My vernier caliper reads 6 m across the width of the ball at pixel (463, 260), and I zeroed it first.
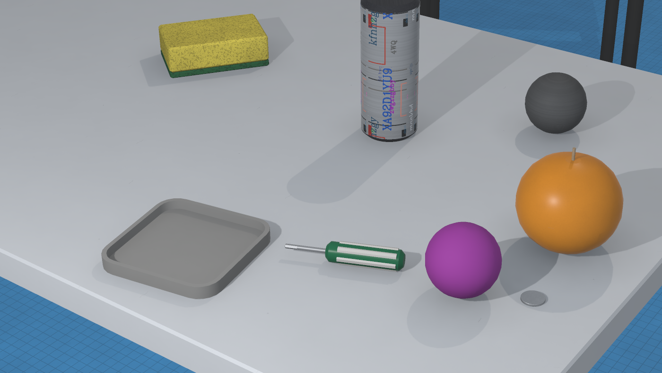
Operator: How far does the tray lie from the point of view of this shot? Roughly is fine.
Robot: That's 95 cm.
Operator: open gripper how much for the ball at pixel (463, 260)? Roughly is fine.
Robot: Roughly 6 cm. The 6 m figure must have the wrong number or unit.
